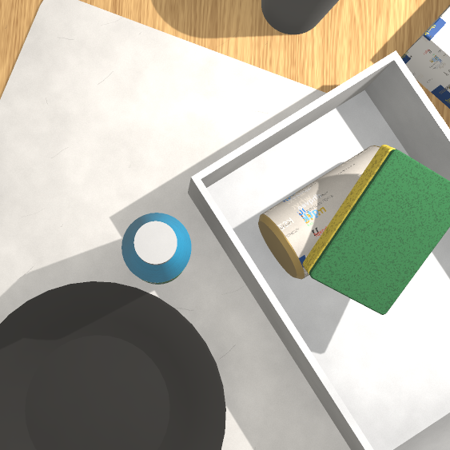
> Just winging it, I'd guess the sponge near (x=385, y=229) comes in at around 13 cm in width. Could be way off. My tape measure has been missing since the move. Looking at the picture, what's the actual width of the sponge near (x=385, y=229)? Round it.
8 cm
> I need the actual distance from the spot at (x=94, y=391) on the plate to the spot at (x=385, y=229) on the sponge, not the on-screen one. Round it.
28 cm
